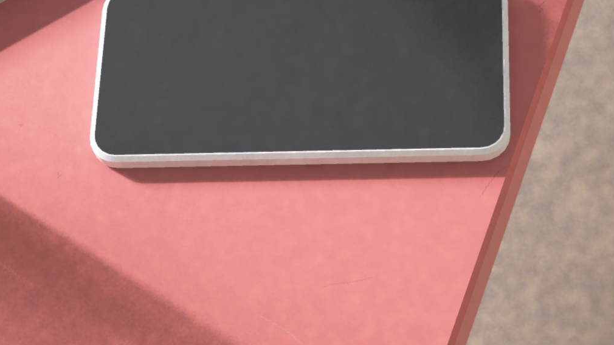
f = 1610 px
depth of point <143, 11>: 57 cm
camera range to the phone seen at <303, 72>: 55 cm
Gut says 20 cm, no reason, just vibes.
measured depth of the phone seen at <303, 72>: 55 cm
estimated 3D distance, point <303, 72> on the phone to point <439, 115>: 5 cm
